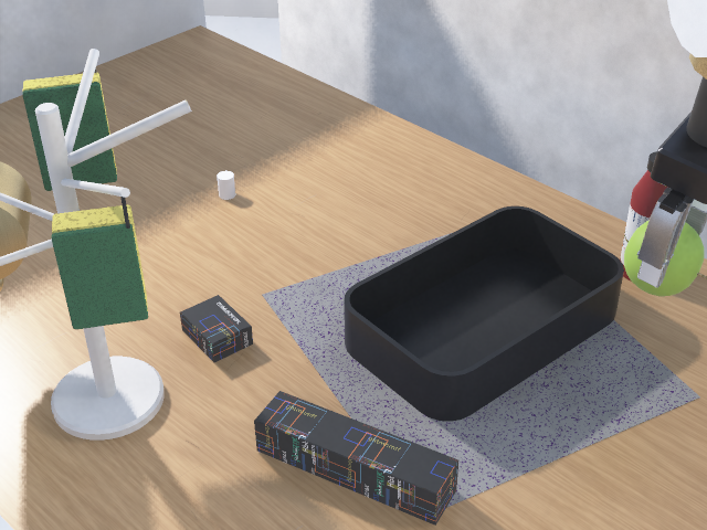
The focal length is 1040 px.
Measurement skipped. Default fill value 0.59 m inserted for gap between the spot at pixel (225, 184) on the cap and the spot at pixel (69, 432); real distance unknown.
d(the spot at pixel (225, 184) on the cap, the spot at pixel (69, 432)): 0.424 m
